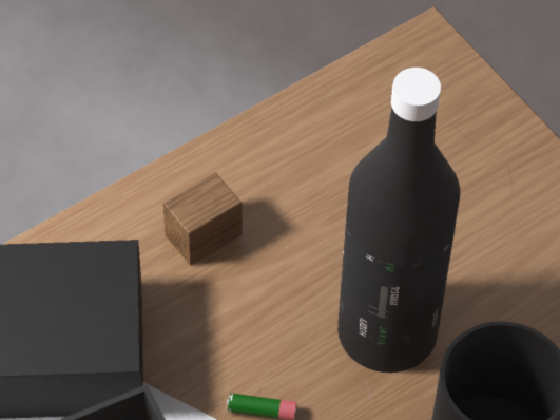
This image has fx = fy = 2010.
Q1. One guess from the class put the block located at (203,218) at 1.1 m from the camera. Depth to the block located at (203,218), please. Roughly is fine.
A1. 1.5 m

